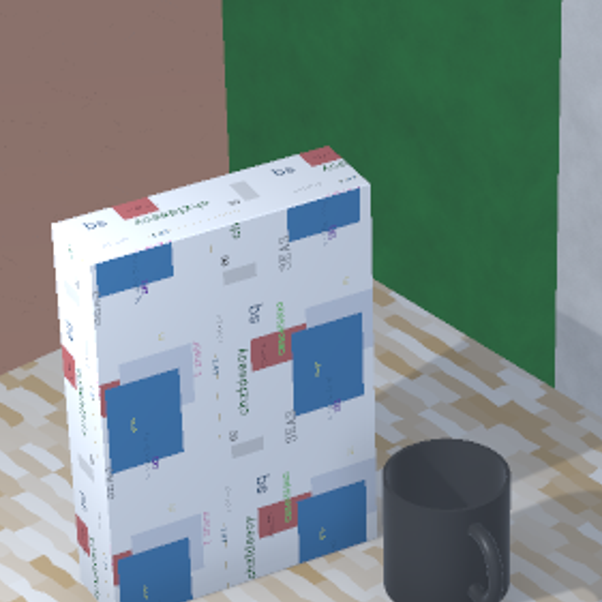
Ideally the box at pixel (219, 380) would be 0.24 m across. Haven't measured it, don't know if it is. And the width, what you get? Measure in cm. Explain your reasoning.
Distance ≈ 231.8 cm
Edges: (68, 397), (373, 372)
Span in pixels = √((373 - 68)² + (397 - 372)²) = 306 px
Focal length ≈ 3540 px
Real span = distance · span in pixels / focal length = 231.8 · 306 / 3540 = 20.0 cm
